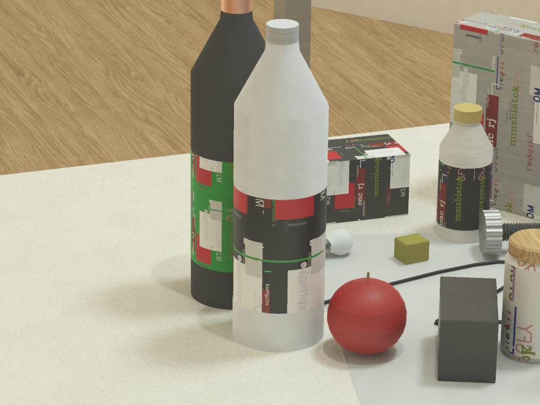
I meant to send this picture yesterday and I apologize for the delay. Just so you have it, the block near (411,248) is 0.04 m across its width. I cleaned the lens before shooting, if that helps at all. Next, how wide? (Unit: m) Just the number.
0.04
